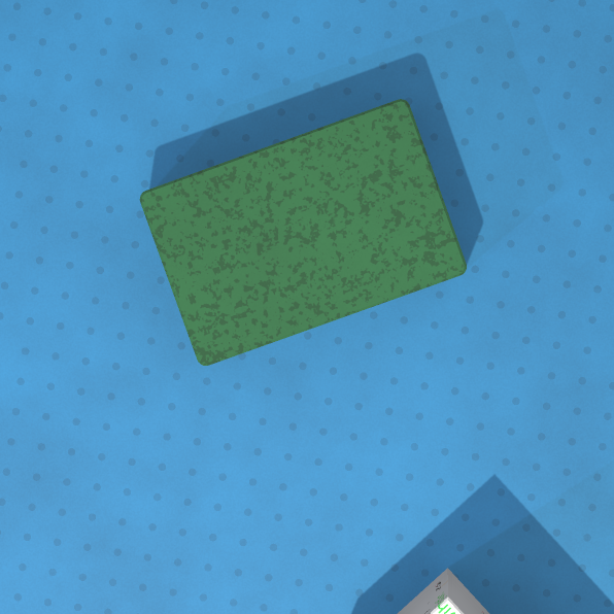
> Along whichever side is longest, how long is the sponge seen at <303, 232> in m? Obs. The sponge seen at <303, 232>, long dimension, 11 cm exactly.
0.11 m.
